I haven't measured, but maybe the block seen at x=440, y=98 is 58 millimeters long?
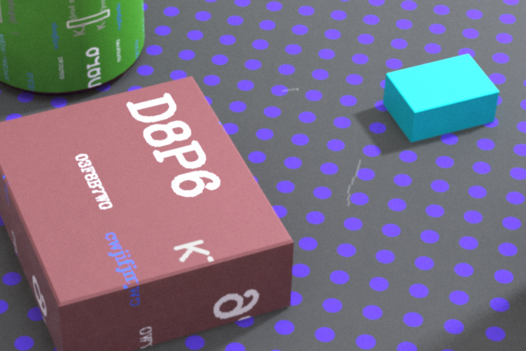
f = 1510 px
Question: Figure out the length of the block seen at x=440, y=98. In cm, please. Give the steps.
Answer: Distance ≈ 55.2 cm
Edges: (388, 110), (492, 84)
Apparent span = sqrt((492 - 388)^2 + (110 - 84)^2) = 107 px
Physical span = distance * apparent span / focal length = 55.2 * 107 / 1510 = 3.9 cm
